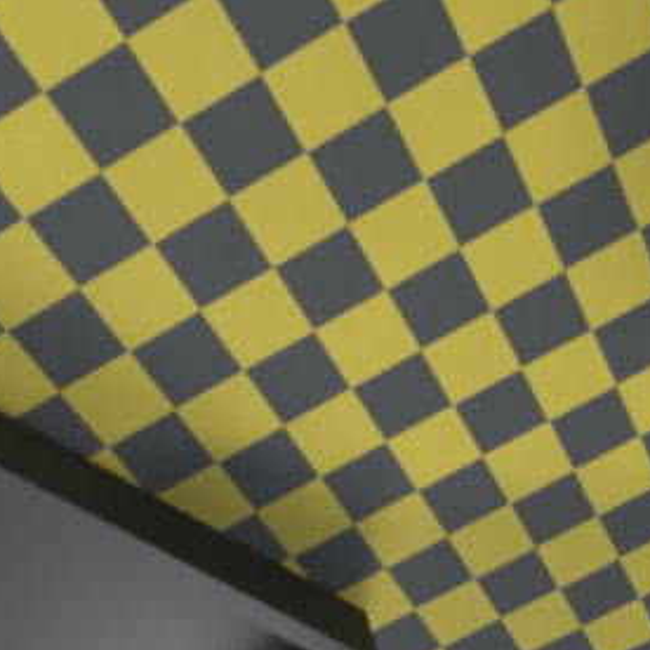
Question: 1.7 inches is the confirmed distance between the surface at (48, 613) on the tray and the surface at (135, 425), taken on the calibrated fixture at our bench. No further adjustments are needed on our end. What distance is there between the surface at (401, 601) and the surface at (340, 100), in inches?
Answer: About 4.2 inches

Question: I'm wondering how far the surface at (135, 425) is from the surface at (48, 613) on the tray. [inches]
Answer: 1.7 inches

